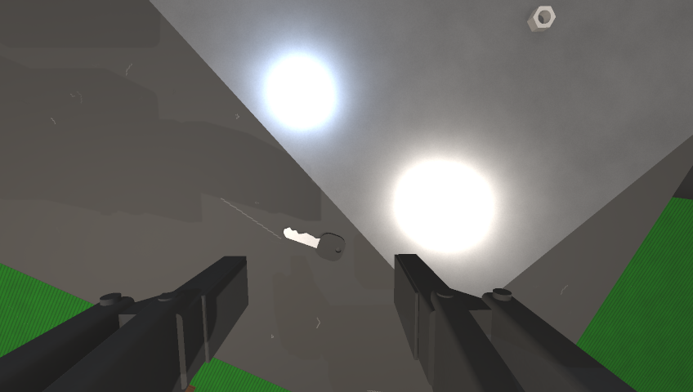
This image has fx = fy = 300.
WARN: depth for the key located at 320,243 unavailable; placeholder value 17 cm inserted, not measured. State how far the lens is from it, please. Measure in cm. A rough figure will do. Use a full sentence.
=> Along the camera's viewing axis, the key located at 320,243 is 22 cm out.
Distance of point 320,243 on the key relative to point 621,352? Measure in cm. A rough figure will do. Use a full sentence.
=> The straight-line distance between point 320,243 on the key and point 621,352 is 156 cm.
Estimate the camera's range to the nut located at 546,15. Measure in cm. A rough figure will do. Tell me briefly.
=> The nut located at 546,15 sits 20 cm from the camera.
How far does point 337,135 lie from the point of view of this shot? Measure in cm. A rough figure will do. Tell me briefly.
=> In camera coordinates, point 337,135 has a depth of 21 cm.
